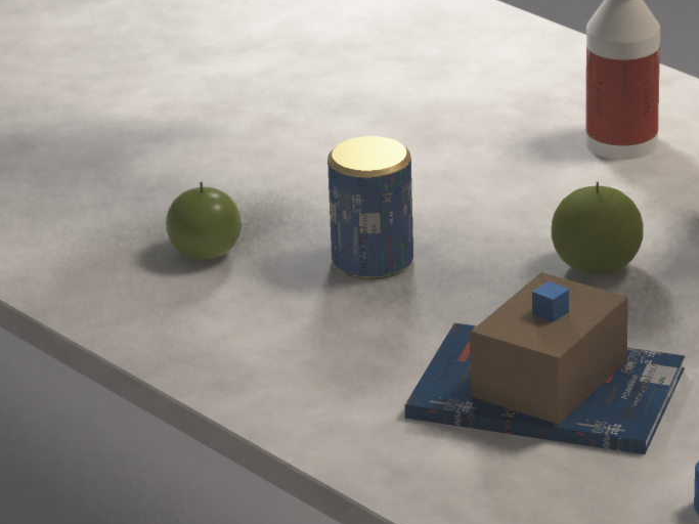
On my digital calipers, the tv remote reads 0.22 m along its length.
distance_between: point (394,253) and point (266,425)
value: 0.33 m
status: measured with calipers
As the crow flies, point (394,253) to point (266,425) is 0.33 m.
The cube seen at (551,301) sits 3.01 m from the camera.
